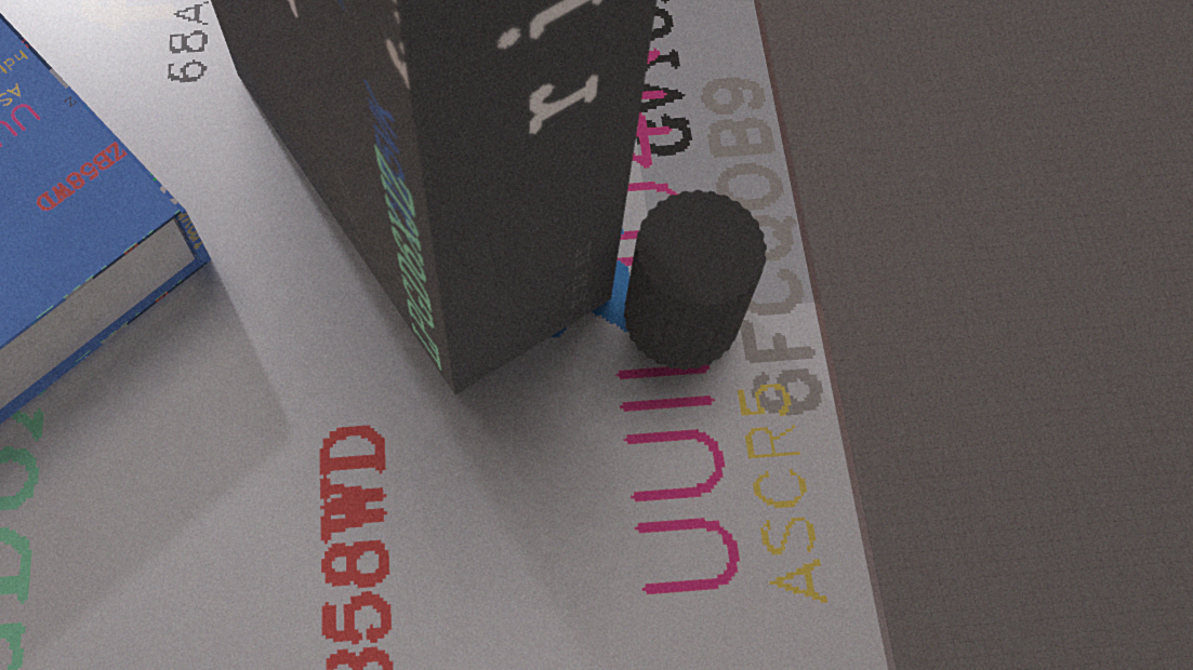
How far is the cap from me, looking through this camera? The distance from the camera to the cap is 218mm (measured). 218mm
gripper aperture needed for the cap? Around 22mm
